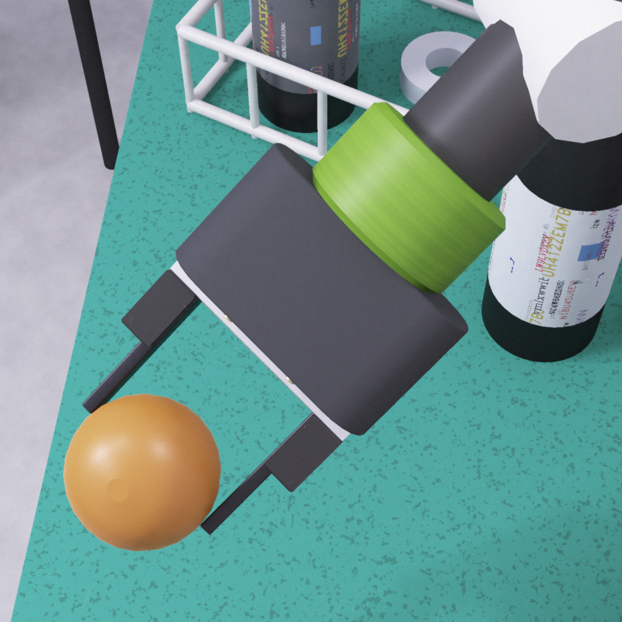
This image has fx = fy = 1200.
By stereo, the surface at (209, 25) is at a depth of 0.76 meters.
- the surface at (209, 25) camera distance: 0.76 meters
